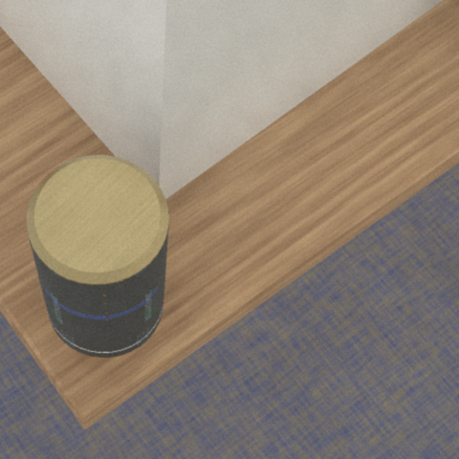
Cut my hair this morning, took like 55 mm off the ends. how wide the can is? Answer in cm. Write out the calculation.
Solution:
Depth ≈ 46.3 cm
Edges: (33, 256), (165, 256)
Apparent span = 165 − 33 = 132 px
Focal length ≈ 1000 px
Actual span = depth × apparent span ÷ focal length = 46.3 × 132 ÷ 1000 = 6.1 cm
